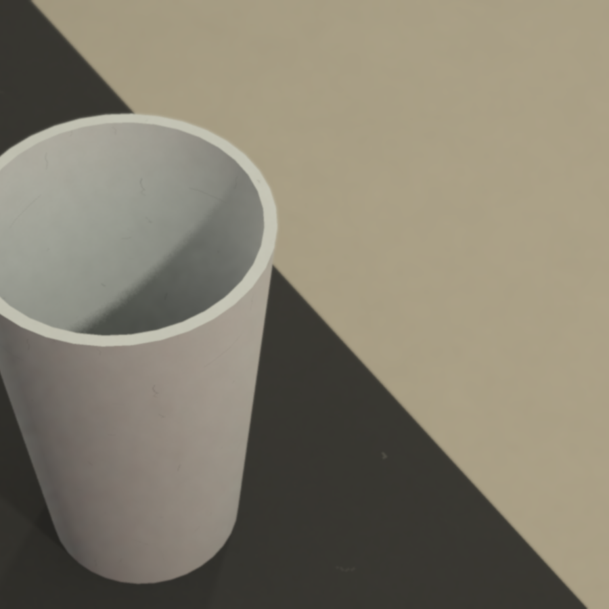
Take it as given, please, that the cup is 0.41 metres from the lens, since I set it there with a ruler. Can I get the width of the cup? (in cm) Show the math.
Depth = 41.0 cm (as stated)
Edges: (7, 389), (266, 298)
Span in pixels = √((266 − 7)² + (389 − 298)²) = 275 px
Focal length ≈ 1810 px
True span = depth × span in pixels ÷ focal length = 41.0 × 275 ÷ 1810 = 6.2 cm
